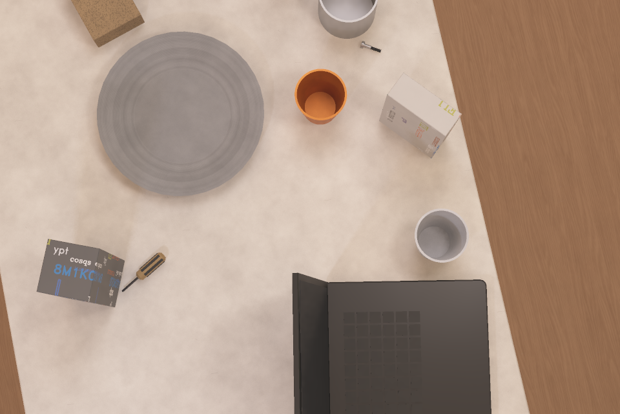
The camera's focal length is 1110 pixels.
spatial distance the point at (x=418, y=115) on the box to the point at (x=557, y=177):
1.19 m
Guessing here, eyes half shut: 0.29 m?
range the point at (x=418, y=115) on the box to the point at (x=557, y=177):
1.19 m
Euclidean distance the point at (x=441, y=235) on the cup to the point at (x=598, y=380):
1.07 m
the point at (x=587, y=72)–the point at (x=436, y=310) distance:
1.21 m
